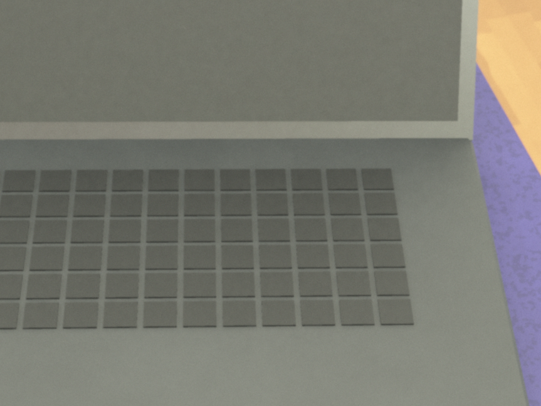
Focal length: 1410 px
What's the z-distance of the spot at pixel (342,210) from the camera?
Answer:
0.736 m
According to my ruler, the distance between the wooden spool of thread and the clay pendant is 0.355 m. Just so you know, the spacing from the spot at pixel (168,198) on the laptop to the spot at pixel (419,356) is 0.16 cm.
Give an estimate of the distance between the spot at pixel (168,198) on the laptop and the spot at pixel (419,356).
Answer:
About 0.161 m, going by the photo. Is 0.16 cm a typo?
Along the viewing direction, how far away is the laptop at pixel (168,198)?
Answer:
0.739 m
